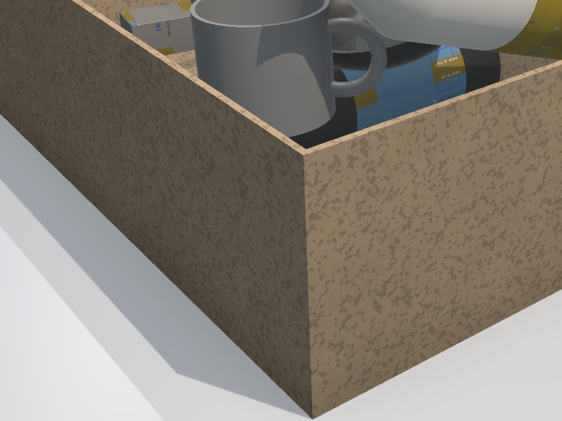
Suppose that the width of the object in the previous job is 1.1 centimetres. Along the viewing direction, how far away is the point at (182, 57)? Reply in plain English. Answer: It's about 102.2 centimetres away.
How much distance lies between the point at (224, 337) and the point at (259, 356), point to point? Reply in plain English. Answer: approx 3.9 centimetres
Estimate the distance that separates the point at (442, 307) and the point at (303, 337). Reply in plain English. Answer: About 9.8 centimetres, straight-line.
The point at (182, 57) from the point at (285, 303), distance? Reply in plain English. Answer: Looks like 51.8 centimetres.
